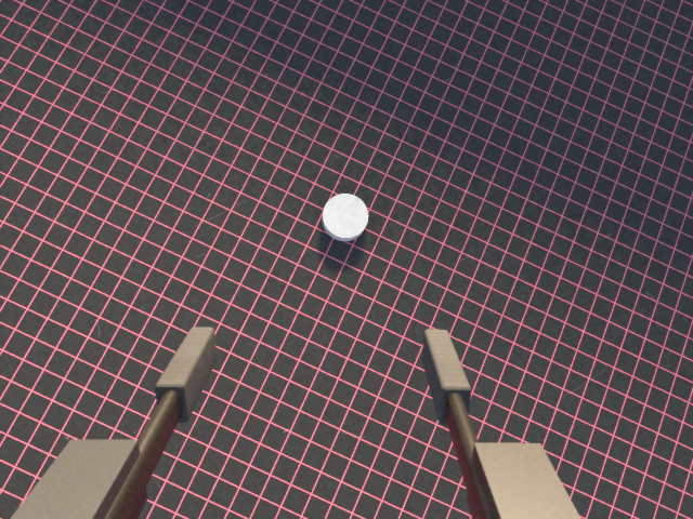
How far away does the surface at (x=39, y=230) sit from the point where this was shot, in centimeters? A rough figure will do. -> 34 centimetres
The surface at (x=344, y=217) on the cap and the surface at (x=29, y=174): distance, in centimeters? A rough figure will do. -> 22 centimetres
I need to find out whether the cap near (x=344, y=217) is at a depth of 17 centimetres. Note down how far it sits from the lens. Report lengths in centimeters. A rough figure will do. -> 34 centimetres
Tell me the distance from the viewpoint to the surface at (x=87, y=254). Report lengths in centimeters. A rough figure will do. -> 34 centimetres
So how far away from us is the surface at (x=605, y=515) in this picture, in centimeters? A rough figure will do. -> 34 centimetres
